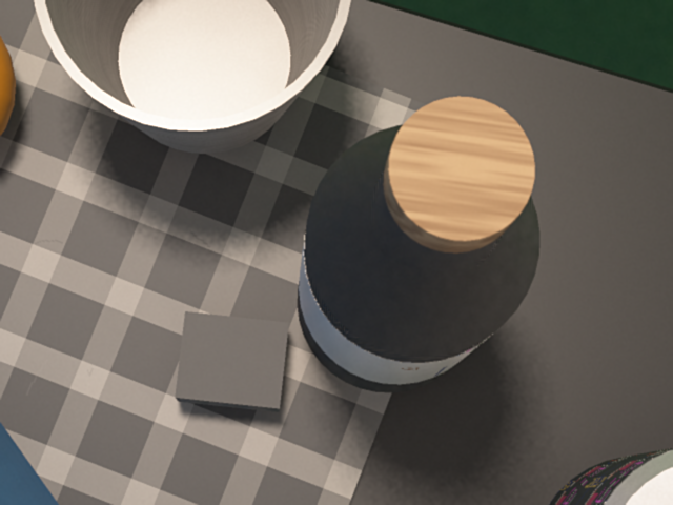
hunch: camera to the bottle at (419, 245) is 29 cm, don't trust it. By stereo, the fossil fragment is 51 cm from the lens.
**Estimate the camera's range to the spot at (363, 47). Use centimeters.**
around 61.3 cm

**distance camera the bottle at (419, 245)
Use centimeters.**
around 39 cm

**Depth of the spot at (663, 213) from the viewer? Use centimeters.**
around 60.9 cm

